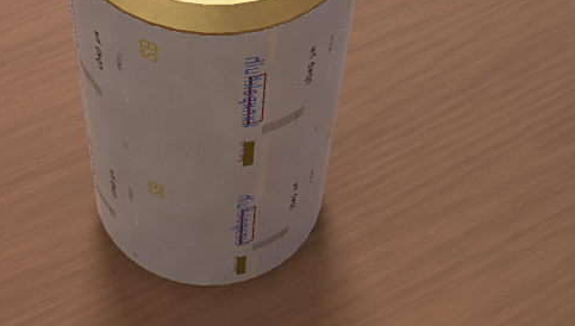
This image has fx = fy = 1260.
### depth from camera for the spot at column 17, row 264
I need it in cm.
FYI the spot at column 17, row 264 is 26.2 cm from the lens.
26.2 cm

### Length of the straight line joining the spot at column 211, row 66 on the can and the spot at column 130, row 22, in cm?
1.4 cm

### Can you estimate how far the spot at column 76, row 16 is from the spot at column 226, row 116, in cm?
2.9 cm

